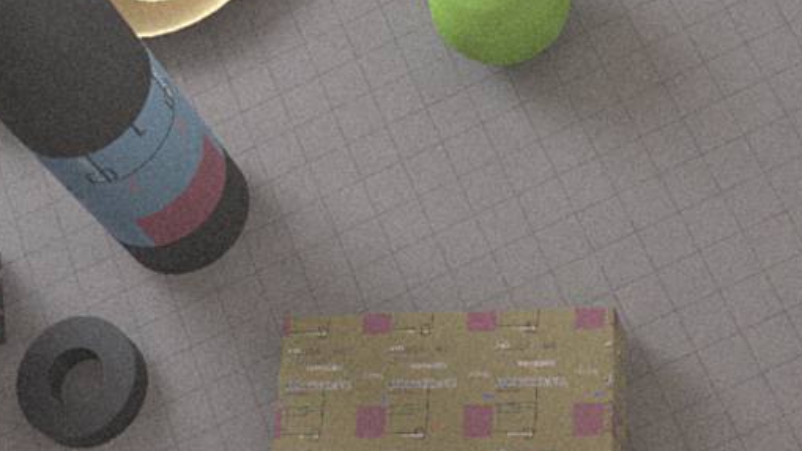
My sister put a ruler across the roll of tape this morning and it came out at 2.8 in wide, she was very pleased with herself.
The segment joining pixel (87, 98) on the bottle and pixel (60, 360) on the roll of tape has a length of 8.5 in.
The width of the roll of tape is 2.8 in.
